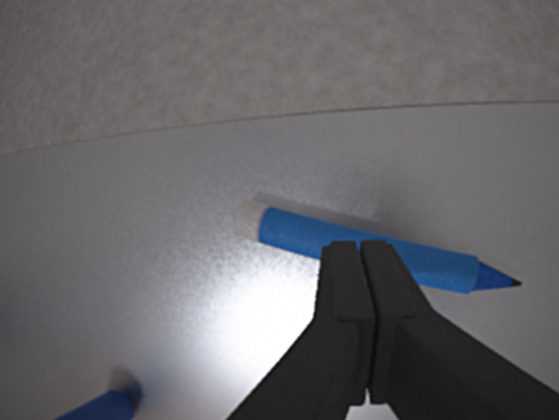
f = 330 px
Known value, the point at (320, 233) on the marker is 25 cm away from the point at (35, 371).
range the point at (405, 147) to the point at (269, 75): 102.5 cm.
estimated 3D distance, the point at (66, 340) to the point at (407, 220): 21.6 cm.
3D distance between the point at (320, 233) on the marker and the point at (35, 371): 25 cm.
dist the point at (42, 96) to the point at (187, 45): 96.2 cm.
